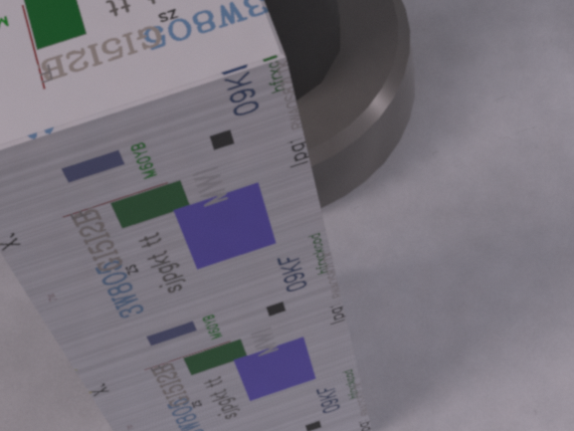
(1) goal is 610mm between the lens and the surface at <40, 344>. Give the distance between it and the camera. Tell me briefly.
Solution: 495mm, roughly.
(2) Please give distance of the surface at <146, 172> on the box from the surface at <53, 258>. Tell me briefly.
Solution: About 34mm apart.
